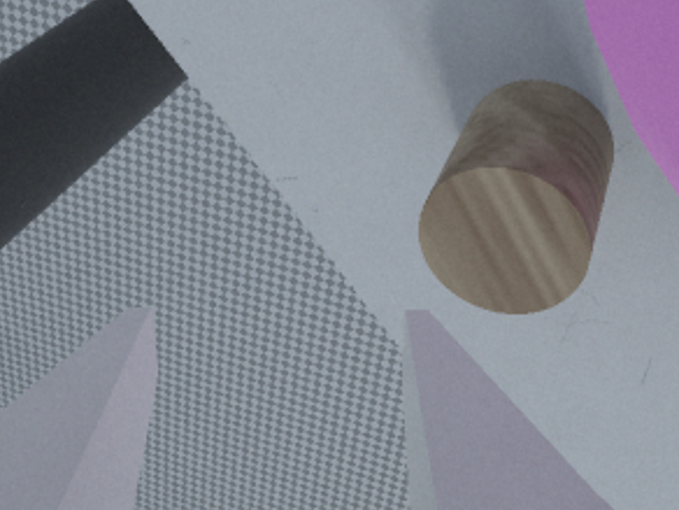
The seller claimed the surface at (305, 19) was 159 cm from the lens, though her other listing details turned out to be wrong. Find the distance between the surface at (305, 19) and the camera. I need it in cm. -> approx. 21 cm
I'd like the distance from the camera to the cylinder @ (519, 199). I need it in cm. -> approx. 17 cm
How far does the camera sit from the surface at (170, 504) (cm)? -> approx. 173 cm
